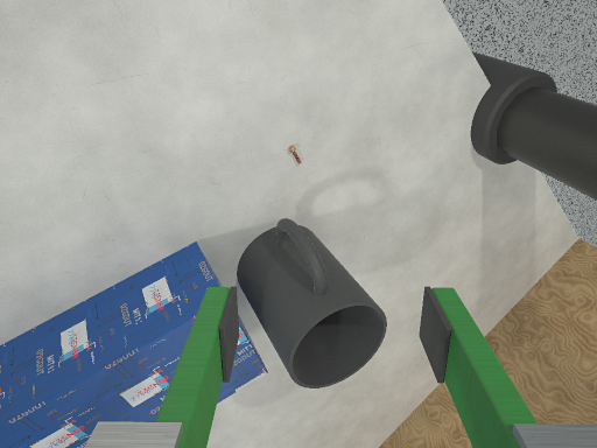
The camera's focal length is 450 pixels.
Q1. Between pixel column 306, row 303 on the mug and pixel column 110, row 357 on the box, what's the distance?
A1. From pixel column 306, row 303 on the mug to pixel column 110, row 357 on the box it is 13.2 centimetres.

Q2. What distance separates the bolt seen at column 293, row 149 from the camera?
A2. The bolt seen at column 293, row 149 has a depth from the camera of 34.7 centimetres.

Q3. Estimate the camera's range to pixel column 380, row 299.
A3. The camera sees pixel column 380, row 299 at a depth of 50.2 centimetres.

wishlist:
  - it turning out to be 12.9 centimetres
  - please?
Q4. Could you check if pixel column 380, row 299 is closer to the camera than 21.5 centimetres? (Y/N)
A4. N

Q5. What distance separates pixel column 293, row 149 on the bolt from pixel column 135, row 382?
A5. Measured in 3D, the distance from pixel column 293, row 149 on the bolt to pixel column 135, row 382 is 19.8 centimetres.

